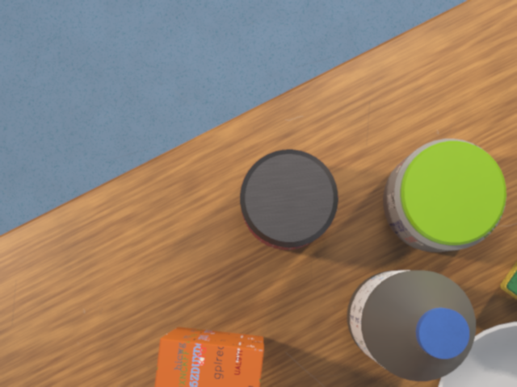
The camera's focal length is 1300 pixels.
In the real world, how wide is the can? Roughly 7.3 cm.
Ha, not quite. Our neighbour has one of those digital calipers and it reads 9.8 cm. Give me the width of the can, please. 9.8 cm, going by the figure you gave.
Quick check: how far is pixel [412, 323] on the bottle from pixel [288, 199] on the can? It comes to 25.4 cm.
